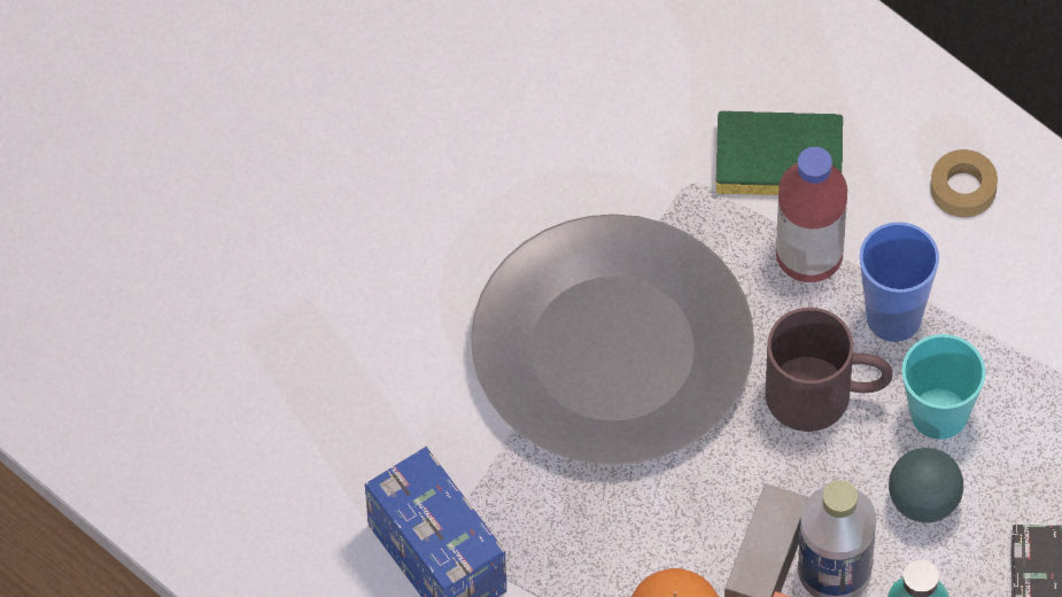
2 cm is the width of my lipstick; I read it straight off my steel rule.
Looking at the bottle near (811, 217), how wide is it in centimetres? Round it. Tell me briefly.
I'd say 6 cm.
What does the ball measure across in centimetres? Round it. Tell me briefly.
My estimate is 6 cm.
